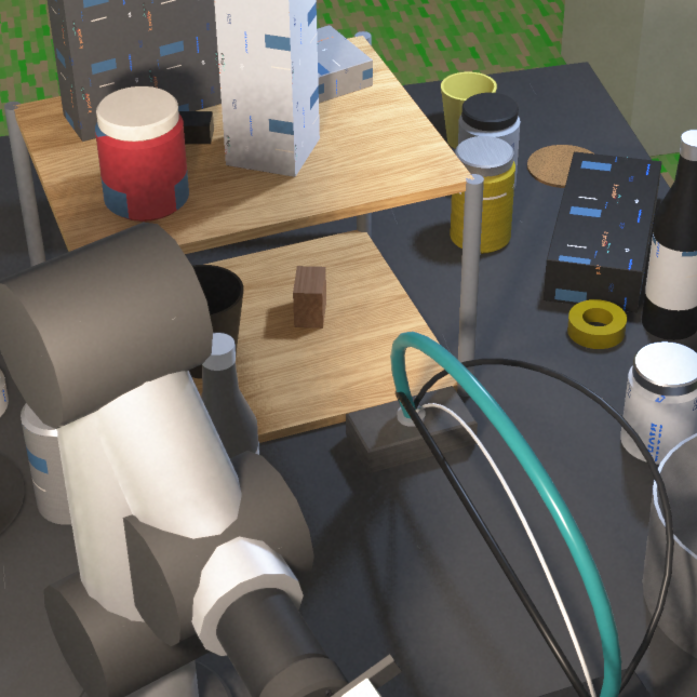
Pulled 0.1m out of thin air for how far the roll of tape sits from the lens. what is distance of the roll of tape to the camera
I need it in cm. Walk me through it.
Physical span: about 6.1 cm
Edge pixels: (567, 324), (626, 324)
Apparent span = 626 - 567 = 59 px
Focal length: about 1640 px
Depth = focal length * physical span / apparent span = 1640 * 6.1 / 59 = 169.6 cm
